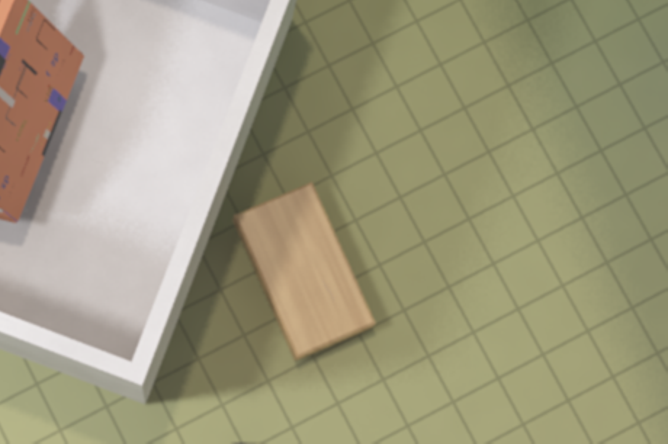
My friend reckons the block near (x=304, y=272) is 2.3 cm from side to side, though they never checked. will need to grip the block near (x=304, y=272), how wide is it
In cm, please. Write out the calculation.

Distance ~ 101.0 cm
Edges: (262, 289), (343, 253)
Span in the image = sqrt((343 - 262)**2 + (289 - 253)**2) = 89 px
Focal length ~ 2160 px
Physical span = distance * span in the image / focal length = 101.0 * 89 / 2160 = 4.2 cm
